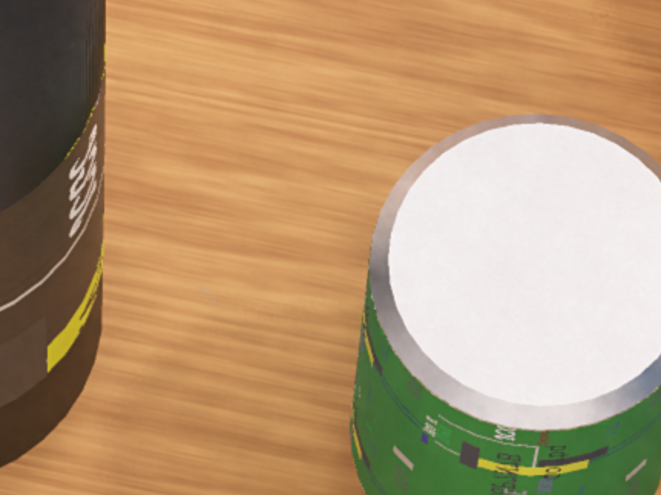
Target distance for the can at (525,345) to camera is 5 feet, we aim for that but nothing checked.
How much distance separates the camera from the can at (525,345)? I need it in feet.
4.4 feet

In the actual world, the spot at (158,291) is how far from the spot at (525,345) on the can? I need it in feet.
0.5 feet

